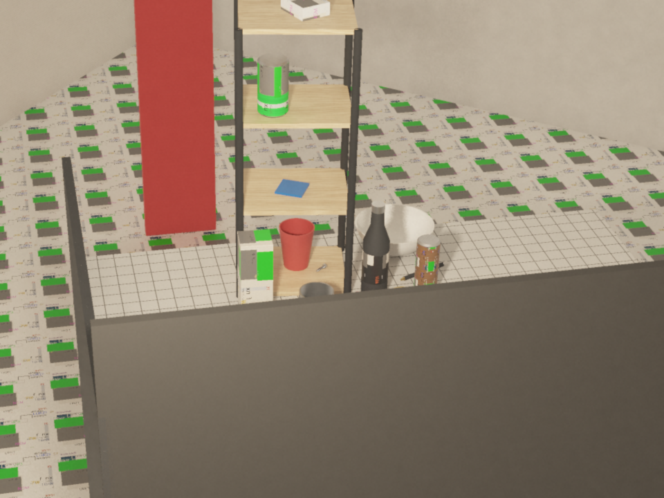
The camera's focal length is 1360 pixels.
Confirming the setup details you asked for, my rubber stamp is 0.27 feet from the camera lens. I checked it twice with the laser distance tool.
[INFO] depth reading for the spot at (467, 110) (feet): 20
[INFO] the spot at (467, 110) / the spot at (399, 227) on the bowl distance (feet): 10
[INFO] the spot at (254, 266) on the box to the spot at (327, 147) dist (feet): 10
